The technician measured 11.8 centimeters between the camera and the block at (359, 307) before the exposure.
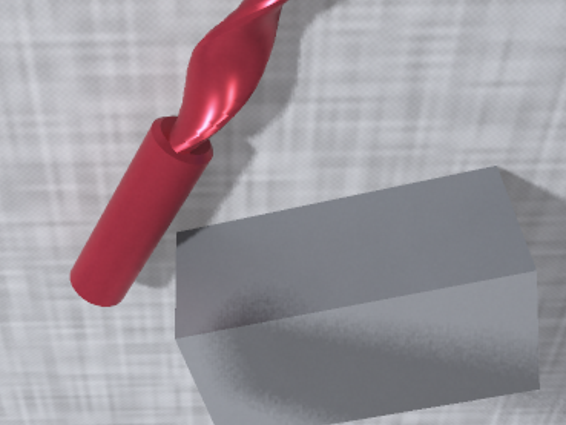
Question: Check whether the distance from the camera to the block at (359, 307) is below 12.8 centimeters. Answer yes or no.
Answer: yes

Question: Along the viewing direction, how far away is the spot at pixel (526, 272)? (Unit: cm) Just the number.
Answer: 11.6

